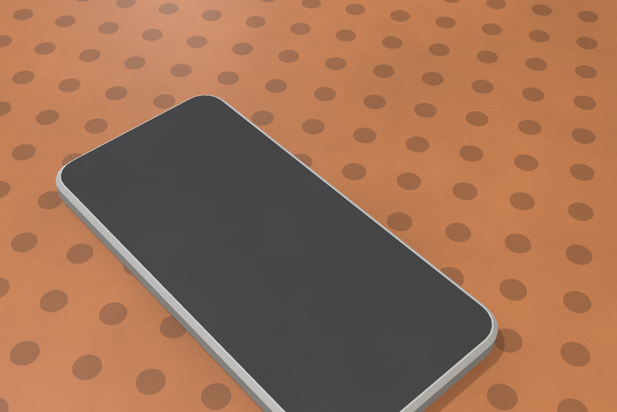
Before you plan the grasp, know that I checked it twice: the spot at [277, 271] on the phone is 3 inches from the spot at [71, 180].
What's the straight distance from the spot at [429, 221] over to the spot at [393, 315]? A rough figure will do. Straight line: 2 inches.
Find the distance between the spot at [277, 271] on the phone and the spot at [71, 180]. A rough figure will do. That's given as 3 inches.
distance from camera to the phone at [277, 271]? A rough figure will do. That's 10 inches.
